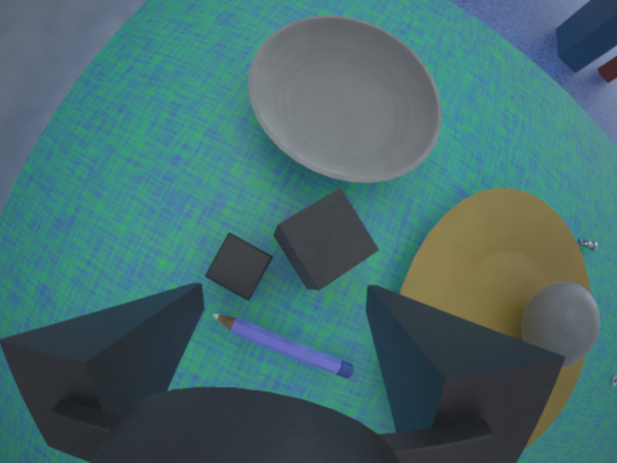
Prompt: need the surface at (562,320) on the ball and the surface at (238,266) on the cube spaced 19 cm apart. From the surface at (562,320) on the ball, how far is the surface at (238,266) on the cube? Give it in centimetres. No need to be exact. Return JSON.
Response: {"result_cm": 21}

